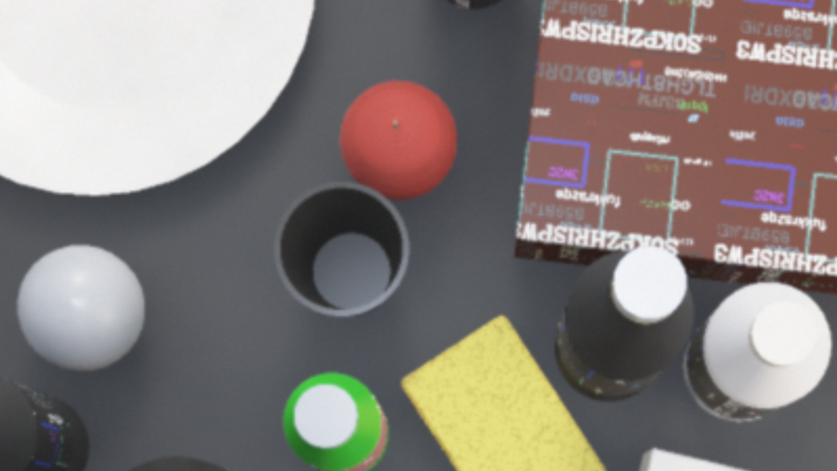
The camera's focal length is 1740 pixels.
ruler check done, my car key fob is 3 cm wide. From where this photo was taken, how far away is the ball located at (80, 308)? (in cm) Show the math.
Real size: about 6.3 cm
Edges: (19, 307), (143, 307)
Apparent size = 143 - 19 = 124 px
Depth = focal length * real size / apparent size = 1740 * 6.3 / 124 = 88.4 cm
